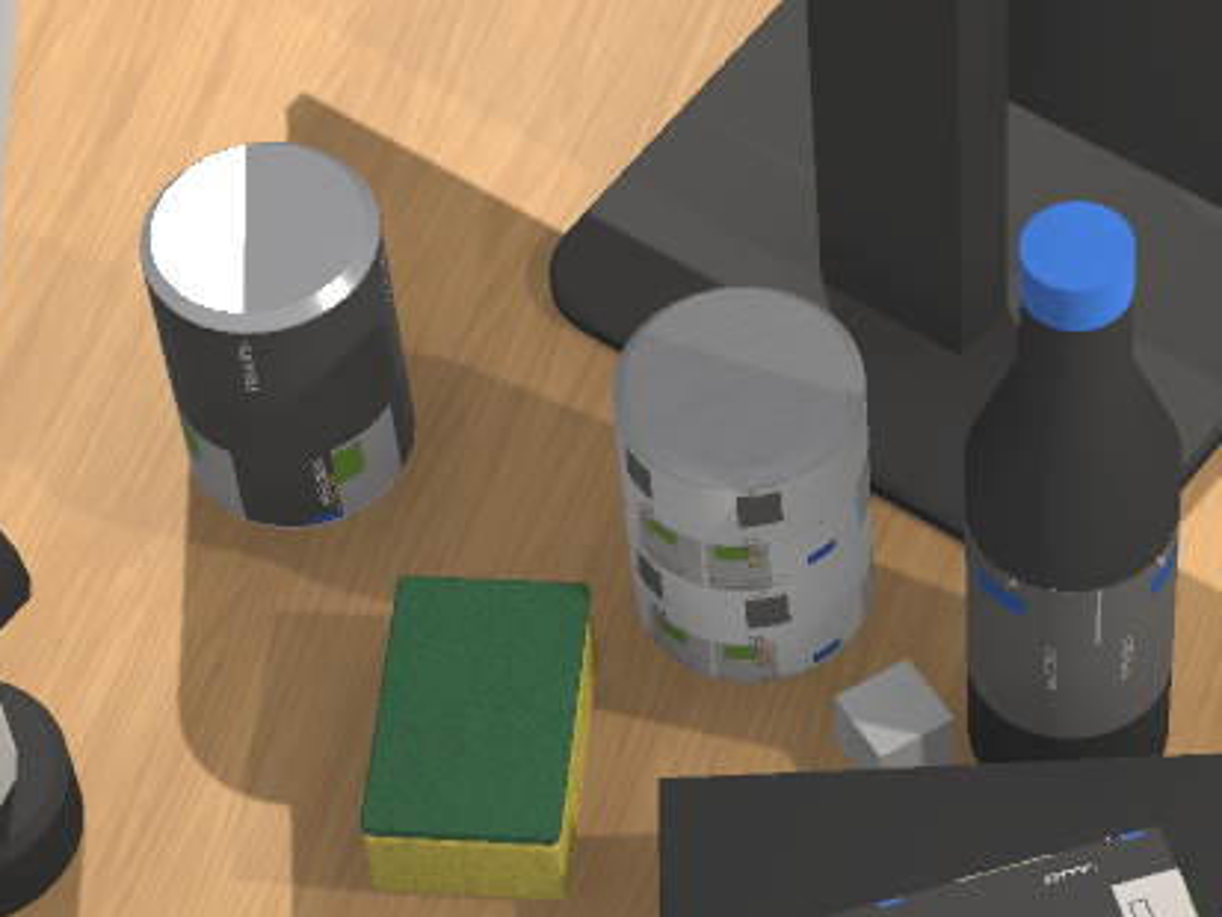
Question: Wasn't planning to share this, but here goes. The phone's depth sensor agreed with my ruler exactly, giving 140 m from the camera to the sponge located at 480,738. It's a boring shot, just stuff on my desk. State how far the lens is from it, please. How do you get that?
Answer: 140 m can't be right, so I'll go by the picture.
Actual size ≈ 6.3 cm
Edge pixels: (376, 723), (584, 749)
Size in the image = √((584 - 376)² + (749 - 723)²) = 210 px
Focal length ≈ 4650 px
Distance from the camera = focal length × actual size / size in the image = 4650 × 6.3 / 210 = 139.5 cm
